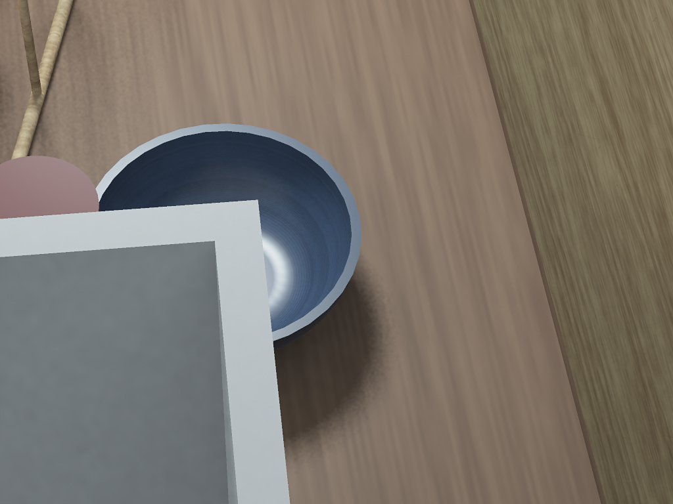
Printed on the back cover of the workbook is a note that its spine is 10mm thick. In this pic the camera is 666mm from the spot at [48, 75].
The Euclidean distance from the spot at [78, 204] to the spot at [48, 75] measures 224mm.
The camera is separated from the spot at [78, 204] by 450mm.
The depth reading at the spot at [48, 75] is 666mm.
